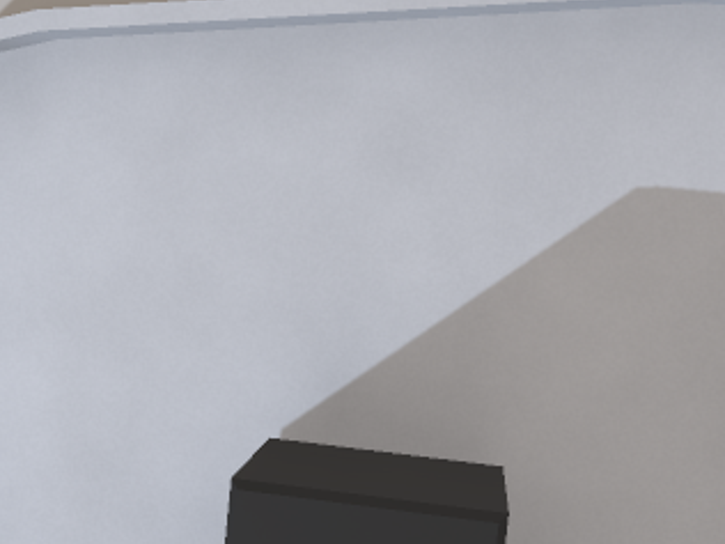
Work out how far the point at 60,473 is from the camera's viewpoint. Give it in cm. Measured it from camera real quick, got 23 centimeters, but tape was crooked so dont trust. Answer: about 26.7 centimeters
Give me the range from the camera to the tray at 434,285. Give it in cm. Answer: about 26 centimeters
